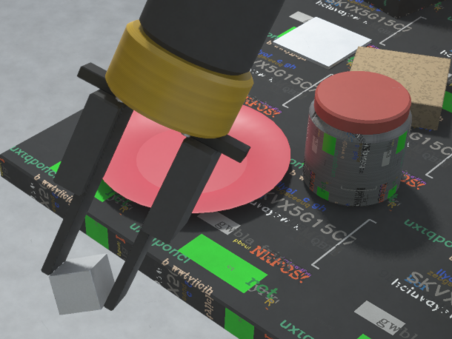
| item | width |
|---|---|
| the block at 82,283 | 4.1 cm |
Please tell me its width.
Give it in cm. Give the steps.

True span = 4.1 cm (as stated)
So the width is 4.1 cm.
